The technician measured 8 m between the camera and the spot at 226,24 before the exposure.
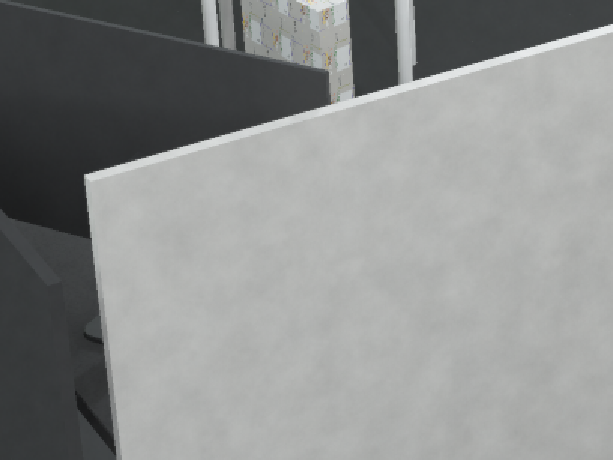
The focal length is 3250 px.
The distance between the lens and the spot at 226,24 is 8 m.
